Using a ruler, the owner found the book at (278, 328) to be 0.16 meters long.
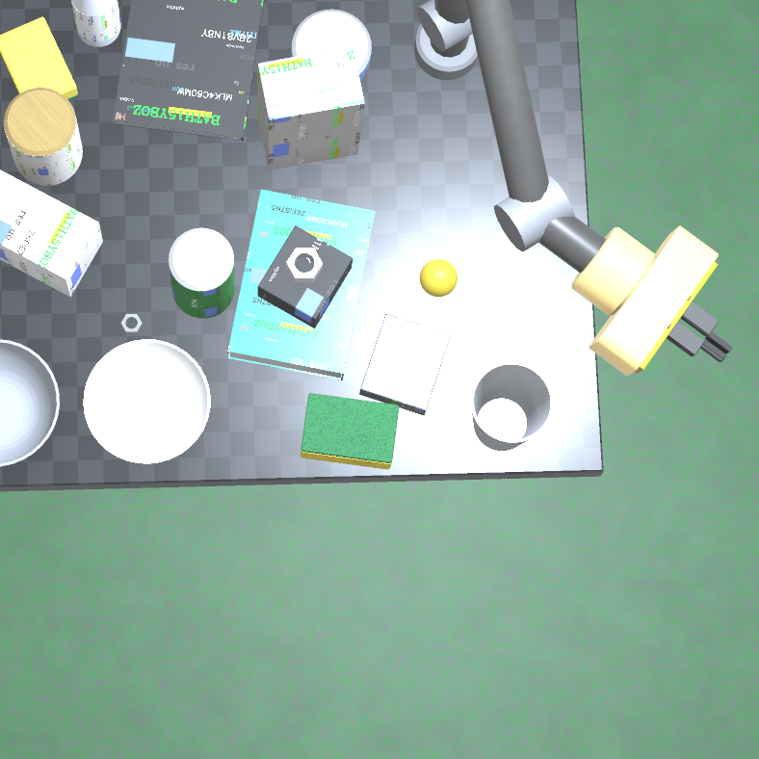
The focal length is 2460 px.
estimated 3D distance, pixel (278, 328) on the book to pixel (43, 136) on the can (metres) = 0.27
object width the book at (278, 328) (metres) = 0.11
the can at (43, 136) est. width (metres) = 0.06
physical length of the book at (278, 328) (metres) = 0.16
